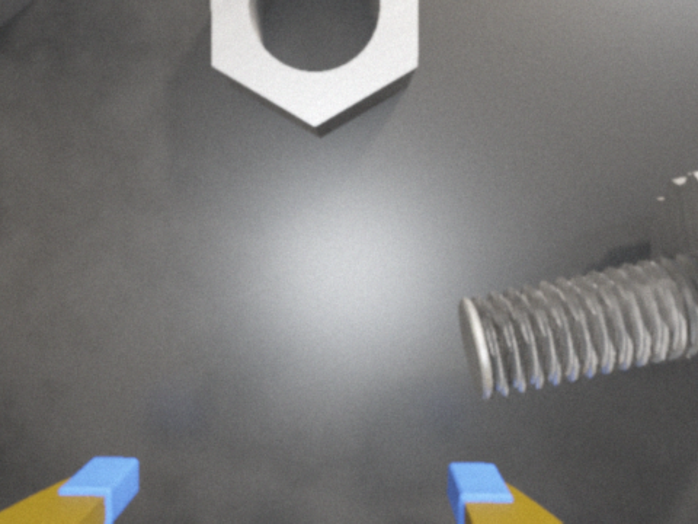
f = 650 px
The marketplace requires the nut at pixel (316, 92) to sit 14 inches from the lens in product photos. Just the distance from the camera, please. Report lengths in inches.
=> 5 inches.
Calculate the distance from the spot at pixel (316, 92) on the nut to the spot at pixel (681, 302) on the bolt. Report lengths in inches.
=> 3 inches.
